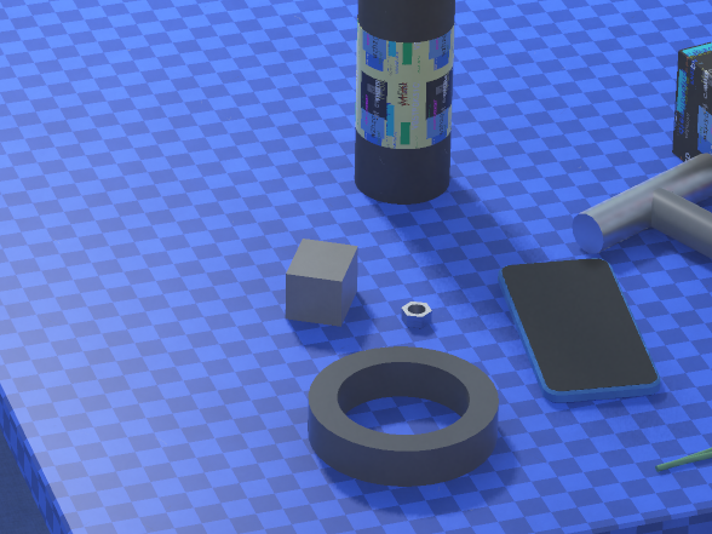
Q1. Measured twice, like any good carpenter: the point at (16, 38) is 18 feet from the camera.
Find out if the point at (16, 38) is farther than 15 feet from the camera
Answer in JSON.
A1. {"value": true}

